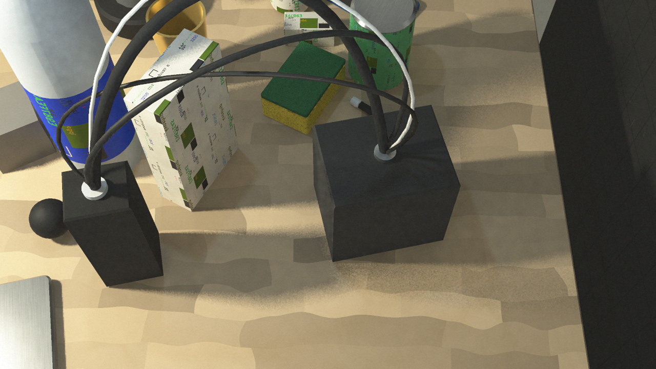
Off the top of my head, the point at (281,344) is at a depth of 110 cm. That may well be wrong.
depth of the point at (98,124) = 56 cm
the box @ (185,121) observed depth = 69 cm
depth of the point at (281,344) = 71 cm
